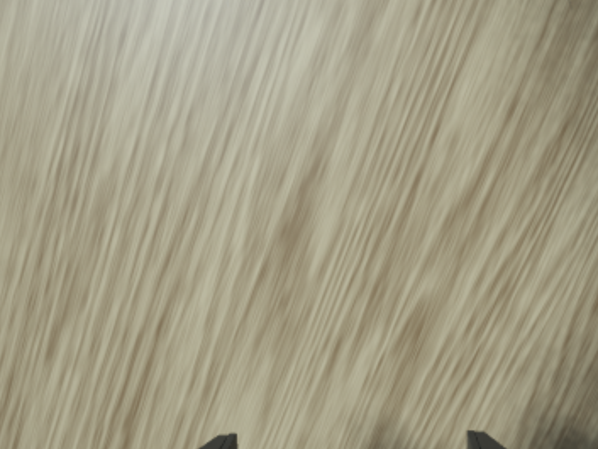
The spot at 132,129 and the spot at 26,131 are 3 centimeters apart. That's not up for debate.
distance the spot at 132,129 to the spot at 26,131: 3 centimeters
